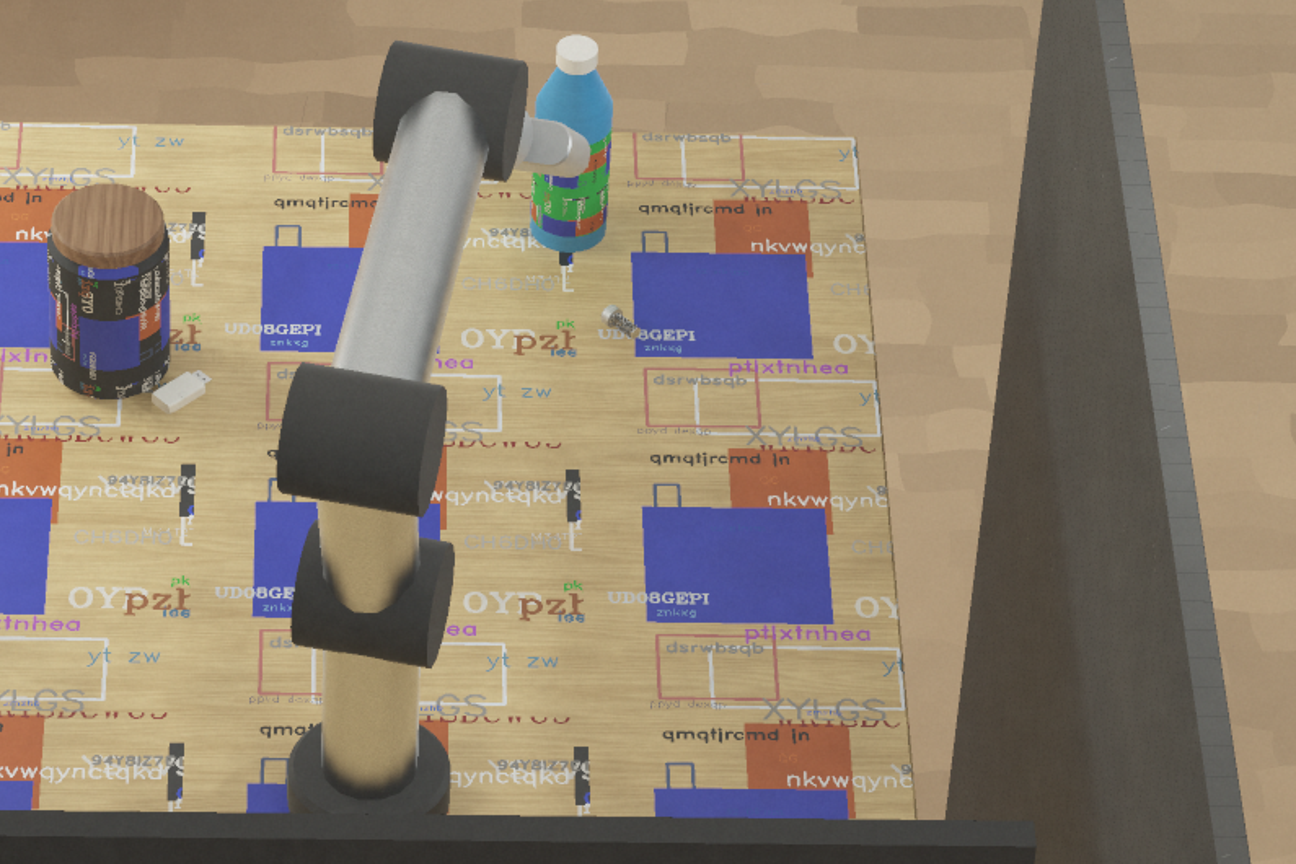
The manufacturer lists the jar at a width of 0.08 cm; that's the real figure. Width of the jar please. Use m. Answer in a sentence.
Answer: Roughly 0.08m. The 0.08 cm figure must have the wrong number or unit.
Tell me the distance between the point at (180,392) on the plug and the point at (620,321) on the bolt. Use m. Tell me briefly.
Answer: Around 0.33m.
